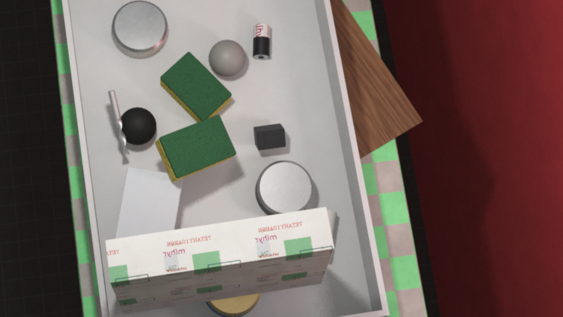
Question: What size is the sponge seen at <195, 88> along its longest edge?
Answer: I'd say 0.1 m.

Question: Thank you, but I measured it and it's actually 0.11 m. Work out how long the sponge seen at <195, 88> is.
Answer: 0.11 m.

